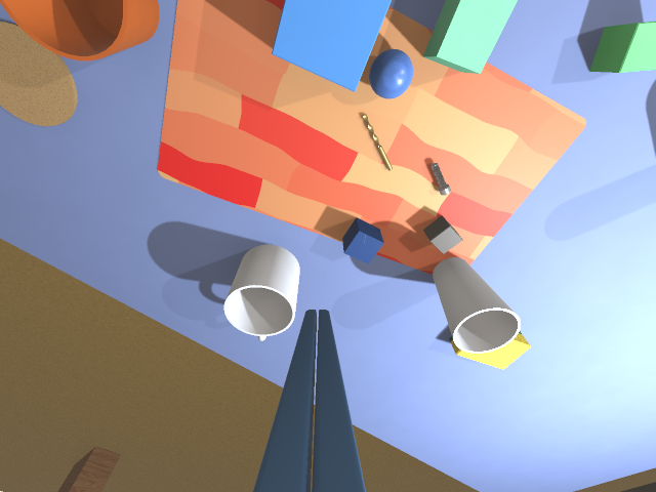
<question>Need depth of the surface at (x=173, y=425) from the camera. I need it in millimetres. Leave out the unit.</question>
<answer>2147</answer>
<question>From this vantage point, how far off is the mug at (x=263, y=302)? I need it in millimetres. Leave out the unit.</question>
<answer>410</answer>
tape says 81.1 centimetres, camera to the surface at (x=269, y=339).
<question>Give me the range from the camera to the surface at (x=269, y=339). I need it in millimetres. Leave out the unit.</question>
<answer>811</answer>
